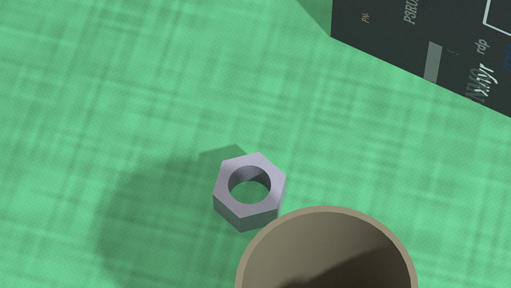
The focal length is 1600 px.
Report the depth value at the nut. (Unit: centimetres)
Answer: approx. 78.3 cm
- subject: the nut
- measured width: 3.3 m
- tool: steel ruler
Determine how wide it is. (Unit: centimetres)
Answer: I think there's been a mix-up: it looks like 3.3 cm, not 3.3 m.
